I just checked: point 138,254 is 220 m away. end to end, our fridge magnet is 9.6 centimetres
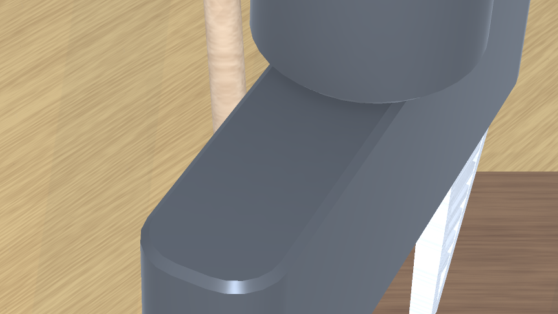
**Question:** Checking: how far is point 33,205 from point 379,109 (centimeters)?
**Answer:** 192.4 centimetres

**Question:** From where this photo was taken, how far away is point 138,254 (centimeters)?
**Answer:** I think there's been a mix-up: it looks like 215.1 centimetres, not 220 m.

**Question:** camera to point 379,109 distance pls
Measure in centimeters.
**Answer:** 34.3 centimetres

